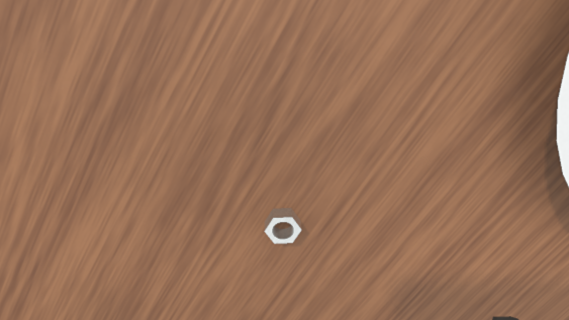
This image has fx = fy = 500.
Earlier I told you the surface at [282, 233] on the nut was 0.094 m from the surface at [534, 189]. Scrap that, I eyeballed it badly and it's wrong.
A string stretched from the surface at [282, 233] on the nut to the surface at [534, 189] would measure 0.079 m.
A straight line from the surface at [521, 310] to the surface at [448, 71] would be 0.099 m long.
